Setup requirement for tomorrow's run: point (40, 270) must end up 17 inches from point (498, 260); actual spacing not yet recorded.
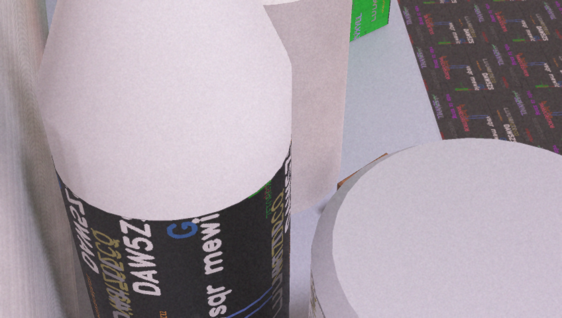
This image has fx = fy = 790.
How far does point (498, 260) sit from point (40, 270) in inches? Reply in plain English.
I get 4.3 inches.
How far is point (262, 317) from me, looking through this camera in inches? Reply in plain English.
Estimated at 8 inches.
